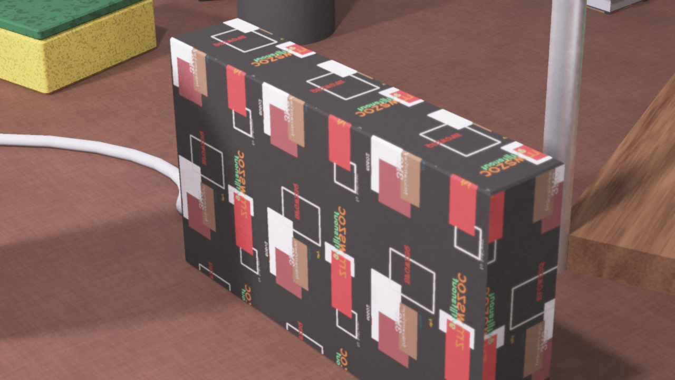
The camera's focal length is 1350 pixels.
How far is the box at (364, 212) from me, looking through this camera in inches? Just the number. 18.5
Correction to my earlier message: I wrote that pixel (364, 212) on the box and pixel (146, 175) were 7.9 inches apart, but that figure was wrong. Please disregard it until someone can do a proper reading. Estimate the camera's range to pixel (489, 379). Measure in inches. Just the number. 17.7
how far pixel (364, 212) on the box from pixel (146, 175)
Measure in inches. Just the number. 8.5
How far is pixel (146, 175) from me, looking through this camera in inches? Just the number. 26
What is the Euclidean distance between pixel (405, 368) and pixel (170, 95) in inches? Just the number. 12.3
